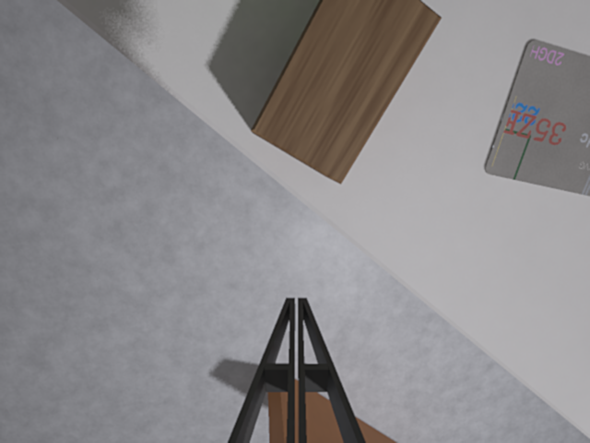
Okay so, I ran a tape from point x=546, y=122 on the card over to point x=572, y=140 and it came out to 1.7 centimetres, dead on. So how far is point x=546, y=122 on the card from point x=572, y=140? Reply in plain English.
Straight line: 1.7 centimetres.

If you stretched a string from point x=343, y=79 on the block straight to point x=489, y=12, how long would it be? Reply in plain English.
It comes to 7.9 centimetres.

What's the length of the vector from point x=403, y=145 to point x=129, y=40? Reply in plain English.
It comes to 11.5 centimetres.

